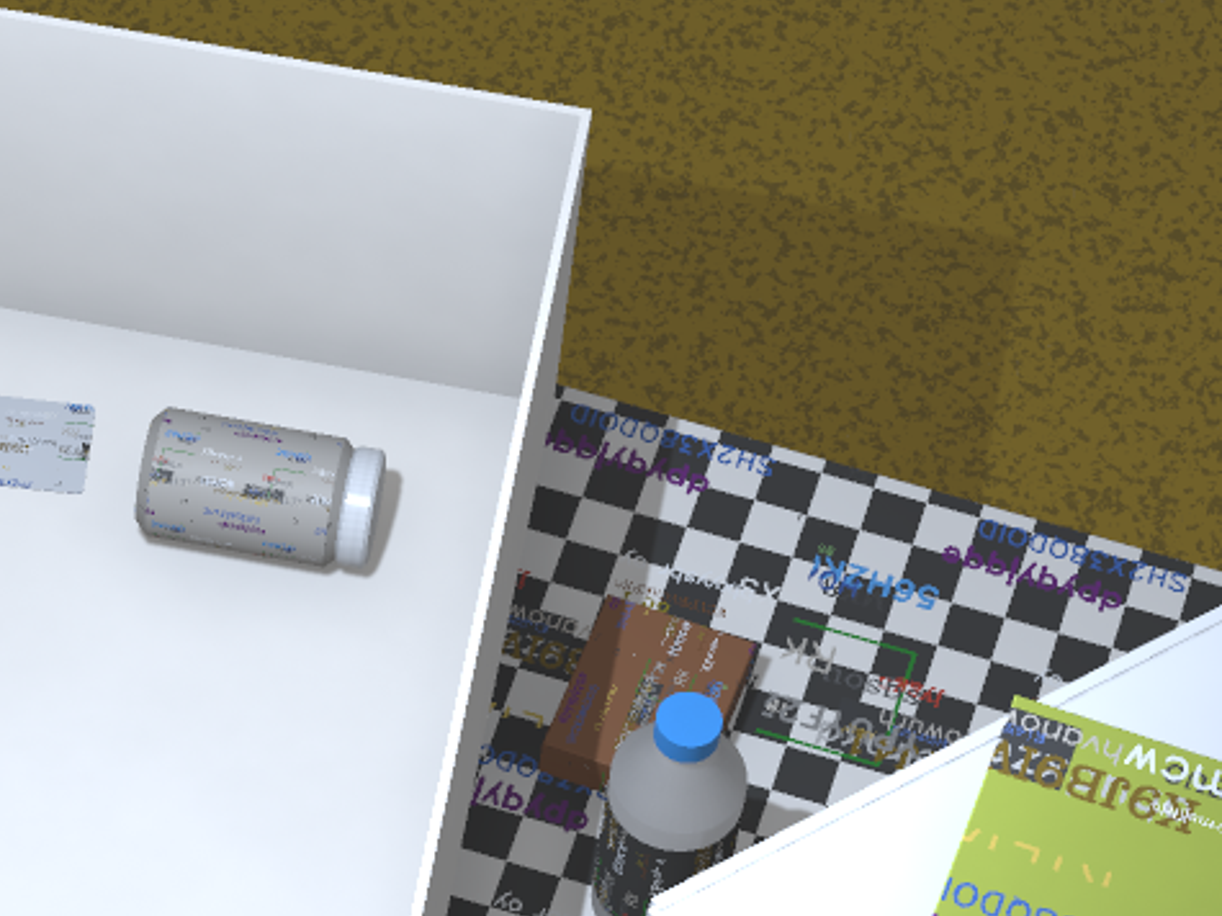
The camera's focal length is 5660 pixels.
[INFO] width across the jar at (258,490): 0.06 meters
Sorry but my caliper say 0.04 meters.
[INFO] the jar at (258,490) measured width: 0.04 meters
